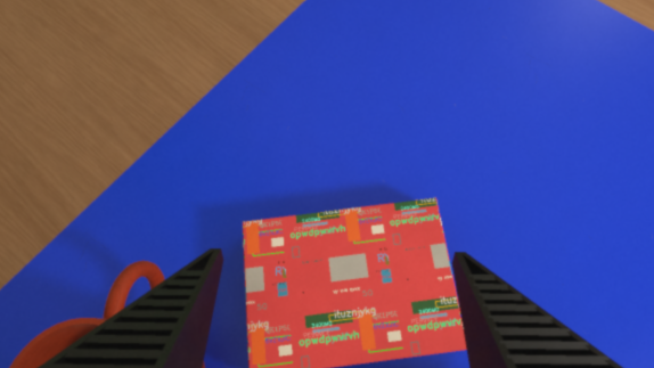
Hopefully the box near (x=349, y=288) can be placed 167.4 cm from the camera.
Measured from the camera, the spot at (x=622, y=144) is 34.5 cm away.
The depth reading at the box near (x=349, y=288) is 29.3 cm.
